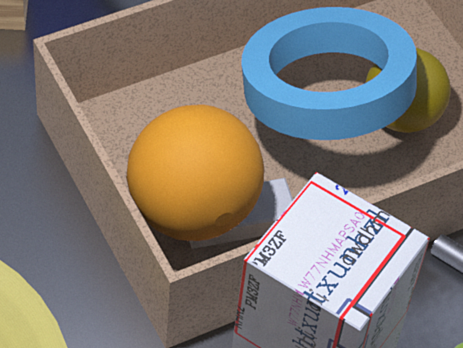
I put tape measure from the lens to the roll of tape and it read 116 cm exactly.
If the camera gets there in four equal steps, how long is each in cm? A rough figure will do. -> 29 cm.
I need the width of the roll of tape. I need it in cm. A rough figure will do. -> 13 cm.
